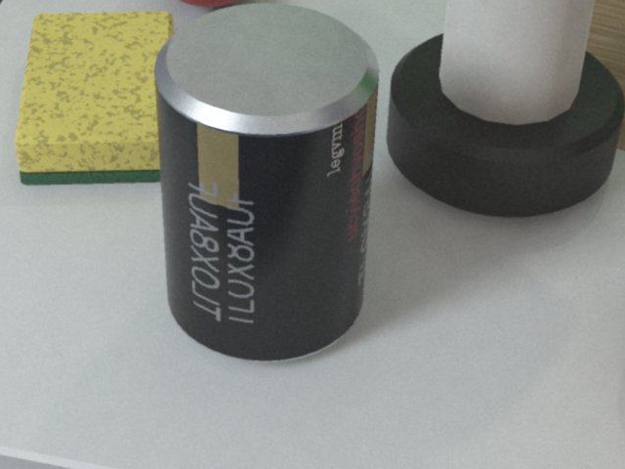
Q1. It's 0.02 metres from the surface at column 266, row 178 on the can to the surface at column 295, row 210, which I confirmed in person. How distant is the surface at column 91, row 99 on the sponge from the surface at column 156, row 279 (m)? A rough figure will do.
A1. 0.11 metres

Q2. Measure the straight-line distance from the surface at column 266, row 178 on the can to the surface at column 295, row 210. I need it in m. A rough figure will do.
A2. 0.02 metres

